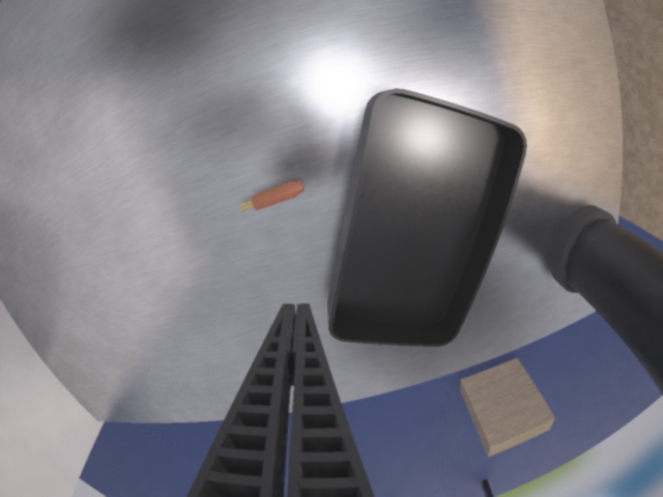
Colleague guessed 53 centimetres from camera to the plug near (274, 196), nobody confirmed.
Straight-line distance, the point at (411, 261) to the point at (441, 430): 193.2 centimetres.
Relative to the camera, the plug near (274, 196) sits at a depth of 20 centimetres.
